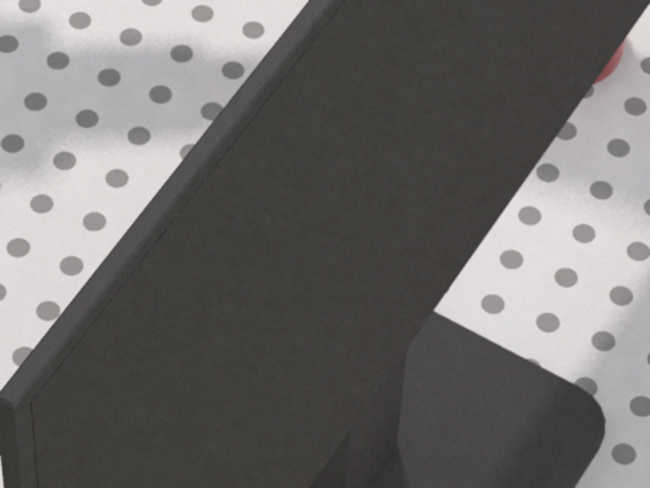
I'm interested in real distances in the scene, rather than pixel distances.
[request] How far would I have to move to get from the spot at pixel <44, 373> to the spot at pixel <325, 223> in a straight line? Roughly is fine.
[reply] about 24 centimeters
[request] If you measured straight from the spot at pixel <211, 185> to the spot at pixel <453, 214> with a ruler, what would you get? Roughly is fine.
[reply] about 35 centimeters
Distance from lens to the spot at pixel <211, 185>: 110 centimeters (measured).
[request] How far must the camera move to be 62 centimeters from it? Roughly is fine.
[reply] 48 centimeters
